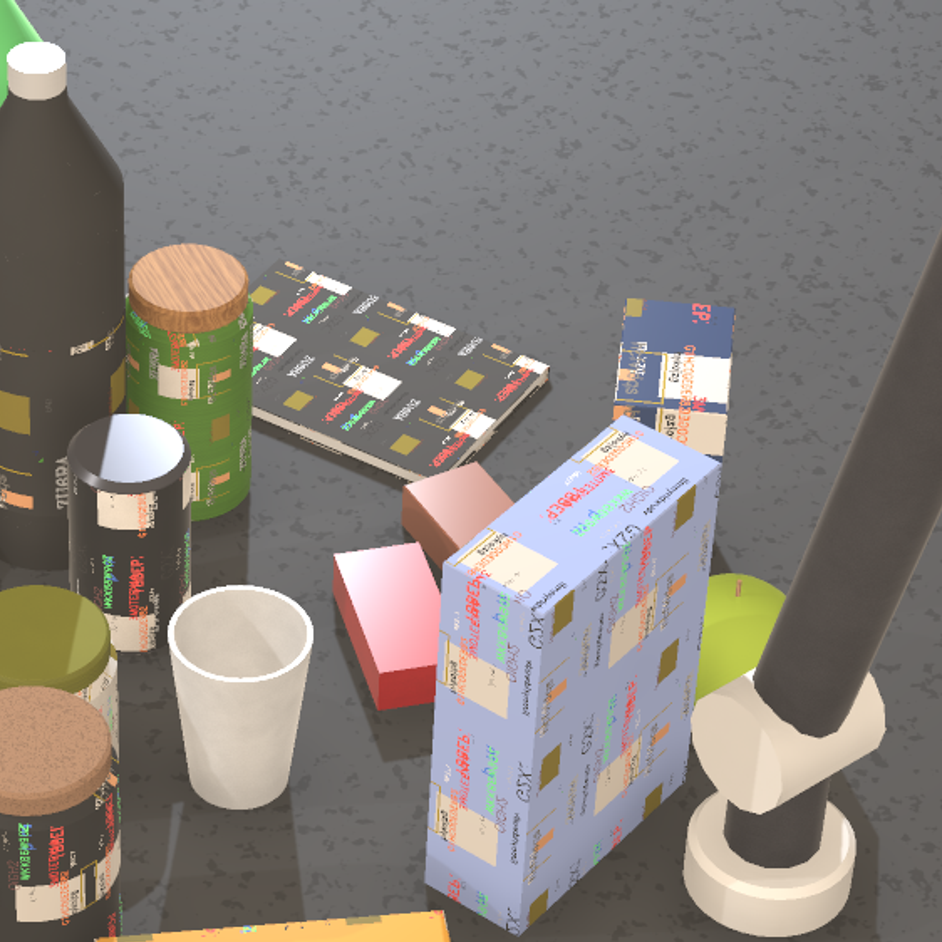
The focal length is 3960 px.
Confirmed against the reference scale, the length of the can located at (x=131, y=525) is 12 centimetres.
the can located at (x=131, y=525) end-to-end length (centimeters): 12
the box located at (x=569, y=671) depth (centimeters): 173
